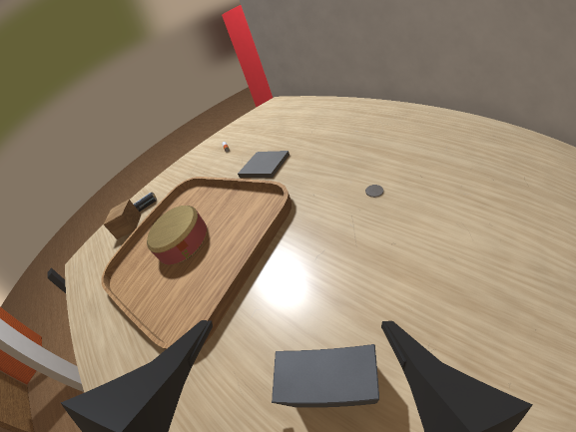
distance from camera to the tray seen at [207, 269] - 0.281 metres
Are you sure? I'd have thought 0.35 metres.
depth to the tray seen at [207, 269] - 0.281 metres
